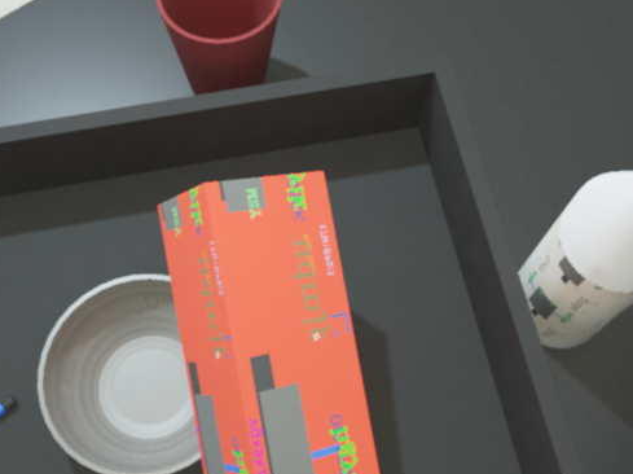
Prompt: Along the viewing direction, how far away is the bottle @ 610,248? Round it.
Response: ~18 in

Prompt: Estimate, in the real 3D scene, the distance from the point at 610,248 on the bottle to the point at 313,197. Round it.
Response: ~6 in

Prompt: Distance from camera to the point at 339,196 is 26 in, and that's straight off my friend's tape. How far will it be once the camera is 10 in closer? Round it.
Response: 16 in

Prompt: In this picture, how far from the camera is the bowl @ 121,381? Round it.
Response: ~23 in

